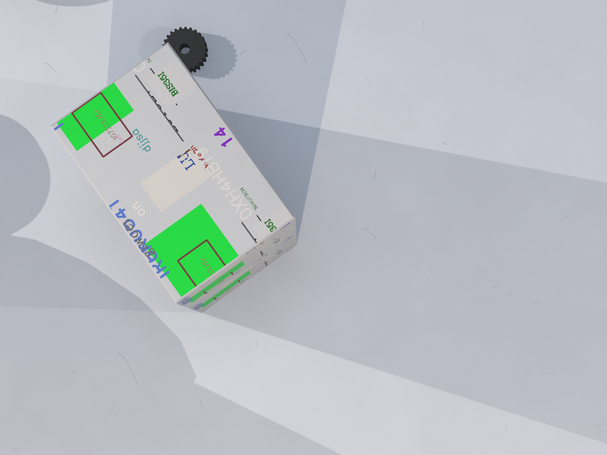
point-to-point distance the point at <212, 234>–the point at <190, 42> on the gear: 19 cm
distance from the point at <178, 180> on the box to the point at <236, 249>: 4 cm
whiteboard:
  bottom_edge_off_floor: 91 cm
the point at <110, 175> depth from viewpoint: 62 cm
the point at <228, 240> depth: 61 cm
